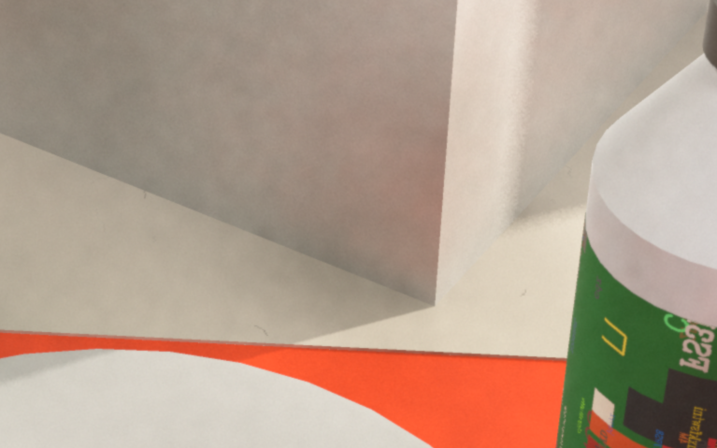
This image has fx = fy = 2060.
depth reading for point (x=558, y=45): 592 mm
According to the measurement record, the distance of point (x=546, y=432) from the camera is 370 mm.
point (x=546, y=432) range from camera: 370 mm
